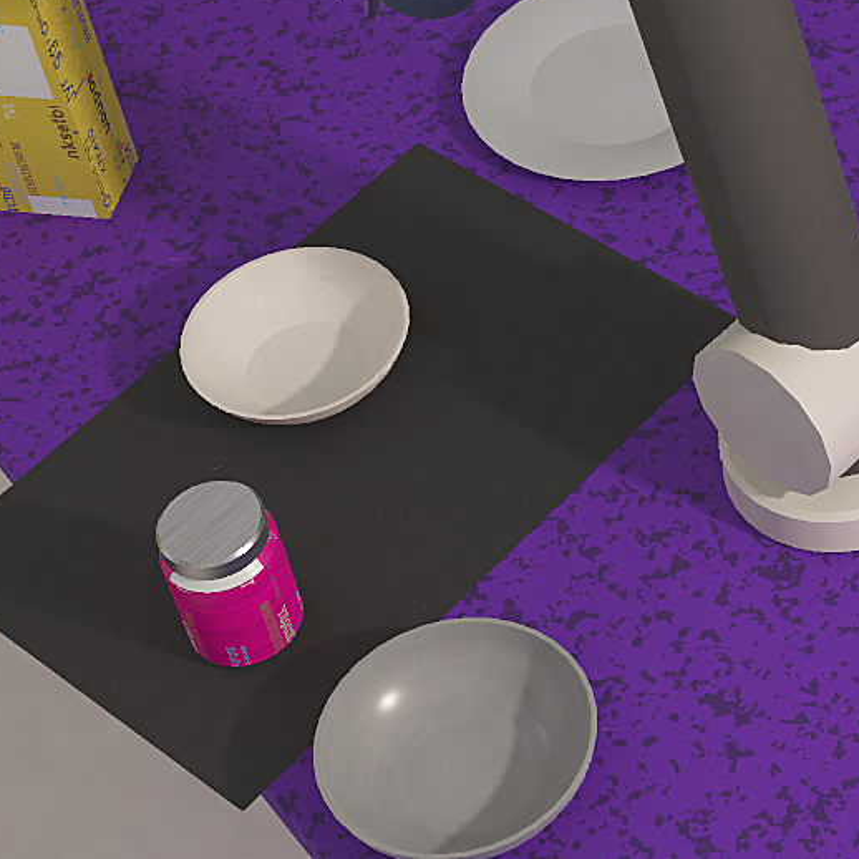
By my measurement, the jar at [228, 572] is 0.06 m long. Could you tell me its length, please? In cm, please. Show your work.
Physical size = 6.0 cm (your figure)
No estimate is needed, so the answer is 6.0 cm.
